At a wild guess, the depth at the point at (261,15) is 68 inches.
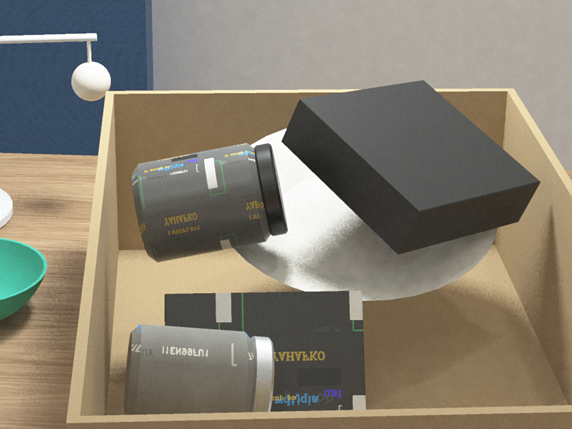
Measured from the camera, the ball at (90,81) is 59.7 inches away.
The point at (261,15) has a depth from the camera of 135.8 inches.
